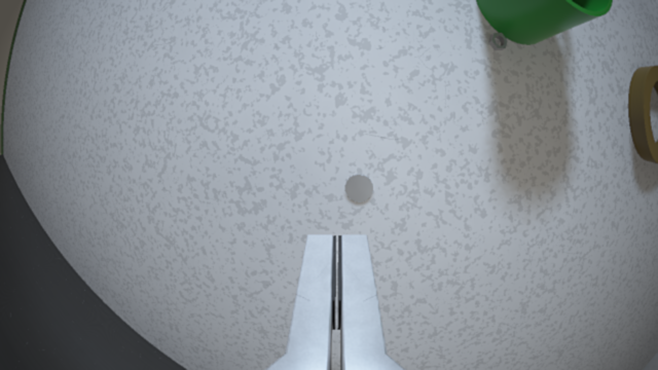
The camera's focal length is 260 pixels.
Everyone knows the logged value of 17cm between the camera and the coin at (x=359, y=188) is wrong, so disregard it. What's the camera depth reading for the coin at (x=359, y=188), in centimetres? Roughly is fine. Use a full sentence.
In camera coordinates, the coin at (x=359, y=188) has a depth of 20cm.
